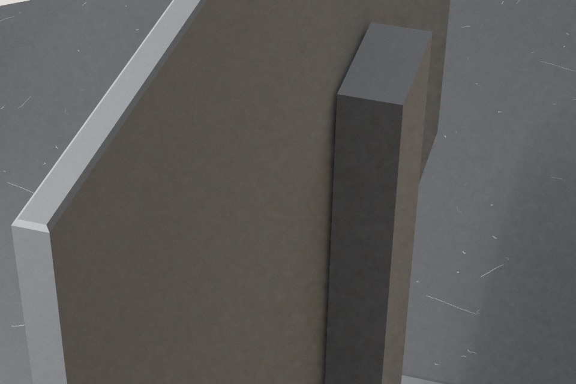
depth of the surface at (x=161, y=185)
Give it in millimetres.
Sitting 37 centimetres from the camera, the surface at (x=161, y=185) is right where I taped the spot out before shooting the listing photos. 370 millimetres
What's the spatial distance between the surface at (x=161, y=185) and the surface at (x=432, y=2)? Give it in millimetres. 485 millimetres
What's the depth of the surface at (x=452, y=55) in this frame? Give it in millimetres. 1206 millimetres
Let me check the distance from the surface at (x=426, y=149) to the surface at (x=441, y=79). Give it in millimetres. 50 millimetres
